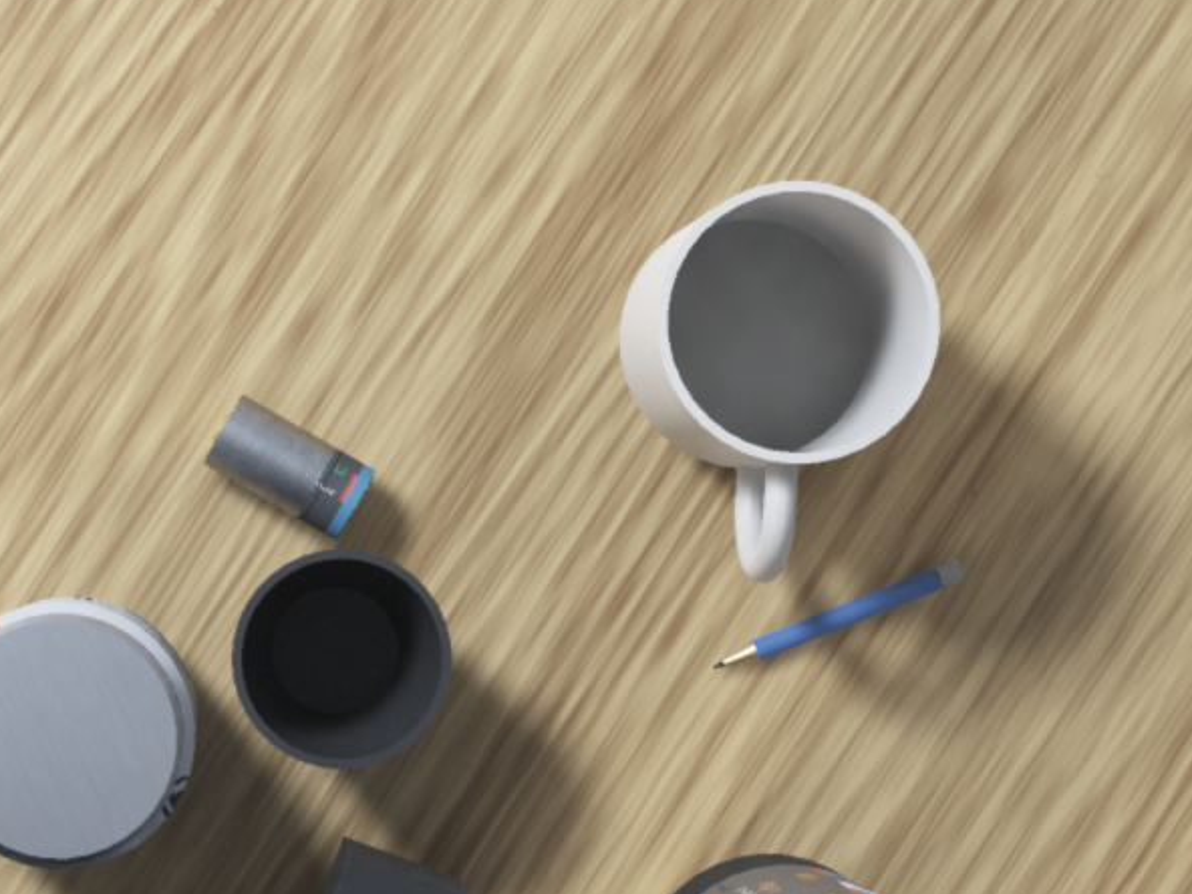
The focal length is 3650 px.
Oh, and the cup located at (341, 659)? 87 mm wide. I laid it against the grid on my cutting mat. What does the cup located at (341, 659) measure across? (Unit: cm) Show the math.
True span = 8.7 cm (your figure)
So the width is 8.7 cm.
